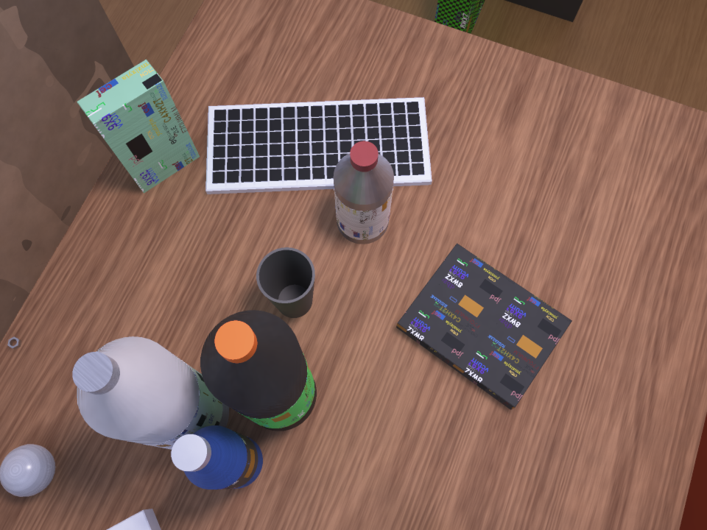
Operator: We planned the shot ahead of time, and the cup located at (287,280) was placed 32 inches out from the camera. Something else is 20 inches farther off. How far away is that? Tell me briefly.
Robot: Going by the figure you gave, it's 52 inches.
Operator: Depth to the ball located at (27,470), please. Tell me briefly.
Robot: The camera is 27.9 inches from the ball located at (27,470).
